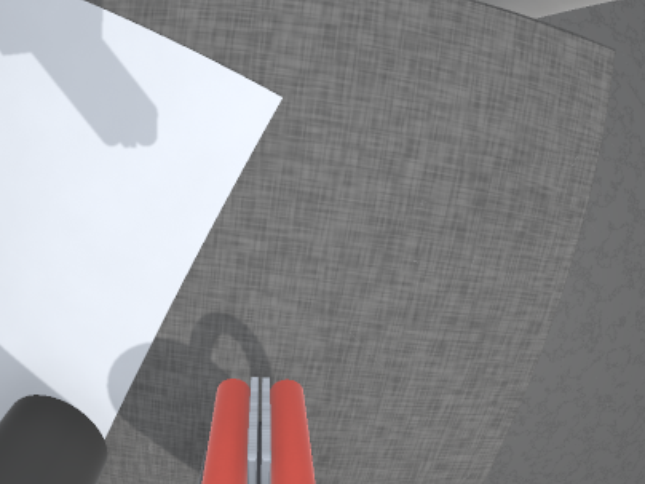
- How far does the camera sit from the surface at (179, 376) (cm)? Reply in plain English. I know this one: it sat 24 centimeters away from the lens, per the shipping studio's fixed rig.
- That's given as 24 cm.
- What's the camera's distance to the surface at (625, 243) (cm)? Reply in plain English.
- The depth is 105.7 cm.
